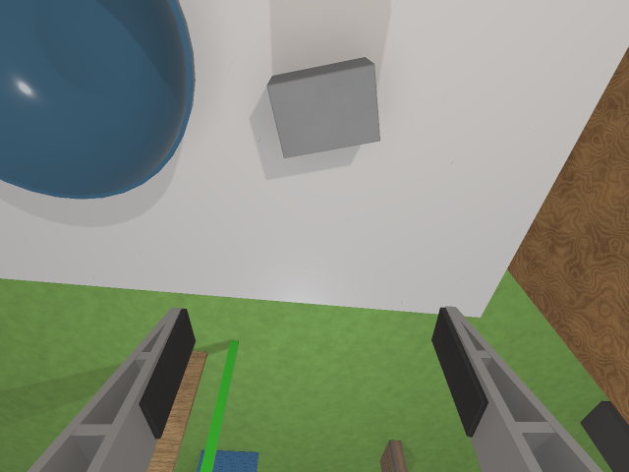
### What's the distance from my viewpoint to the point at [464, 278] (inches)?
15.3 inches

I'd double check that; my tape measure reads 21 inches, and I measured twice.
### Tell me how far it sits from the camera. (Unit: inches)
21 inches

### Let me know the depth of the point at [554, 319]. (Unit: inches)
23.8 inches

